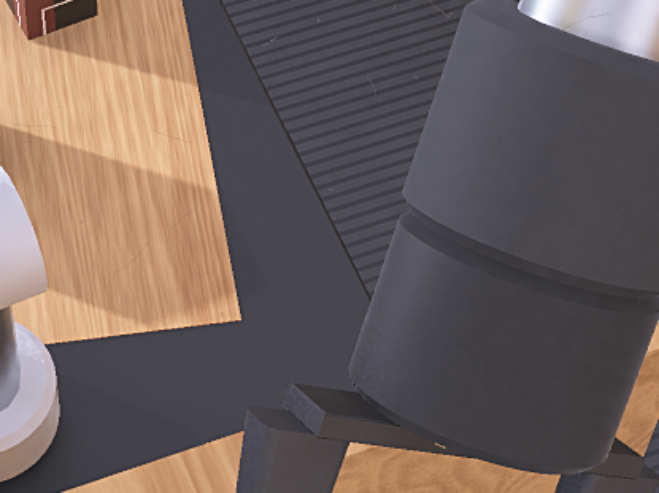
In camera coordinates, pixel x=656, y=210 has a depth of 17.4 inches.
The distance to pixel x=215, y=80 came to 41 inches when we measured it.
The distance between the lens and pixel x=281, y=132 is 40.4 inches.
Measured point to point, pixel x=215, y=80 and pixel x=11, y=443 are 9.6 inches apart.
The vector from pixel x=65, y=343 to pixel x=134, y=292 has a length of 1.6 inches.
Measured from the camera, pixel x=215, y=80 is 41 inches away.
